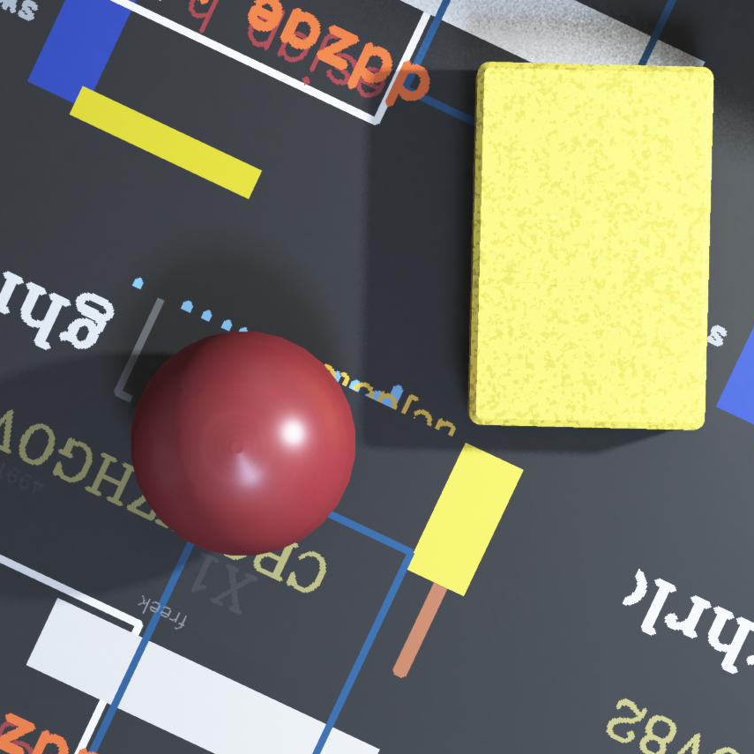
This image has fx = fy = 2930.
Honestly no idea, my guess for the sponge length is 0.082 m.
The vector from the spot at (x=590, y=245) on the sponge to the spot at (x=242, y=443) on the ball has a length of 0.122 m.
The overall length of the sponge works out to 0.108 m.
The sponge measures 0.07 m across.
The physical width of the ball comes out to 0.065 m.
